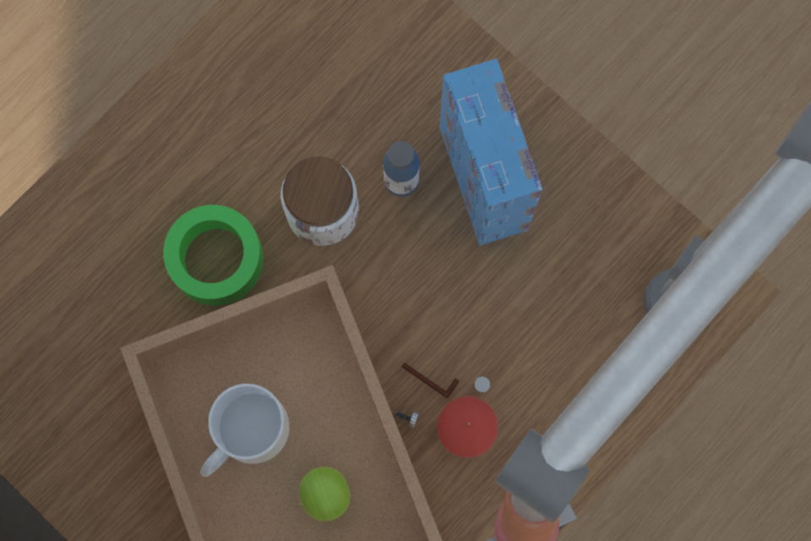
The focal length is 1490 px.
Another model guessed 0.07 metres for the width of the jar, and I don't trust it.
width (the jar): 0.08 metres
